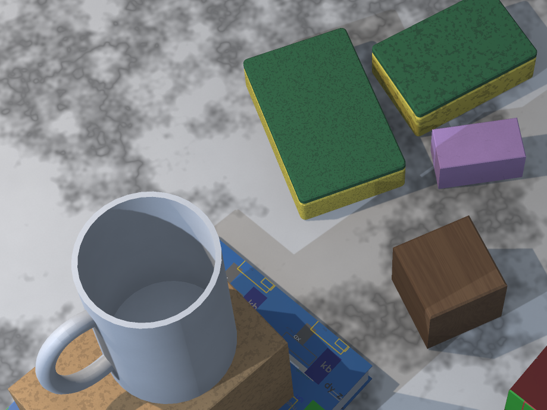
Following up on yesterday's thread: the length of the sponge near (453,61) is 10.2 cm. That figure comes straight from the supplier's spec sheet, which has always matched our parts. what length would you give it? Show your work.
Actual span: about 10.2 cm (given)
So the length is 10.2 cm.
